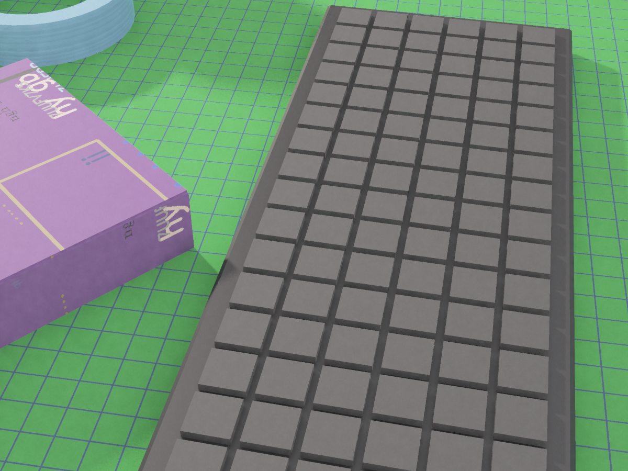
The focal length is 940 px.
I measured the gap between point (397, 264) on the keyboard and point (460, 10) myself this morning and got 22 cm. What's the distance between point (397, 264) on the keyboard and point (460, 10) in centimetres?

22 cm

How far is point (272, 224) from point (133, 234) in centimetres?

about 5 cm

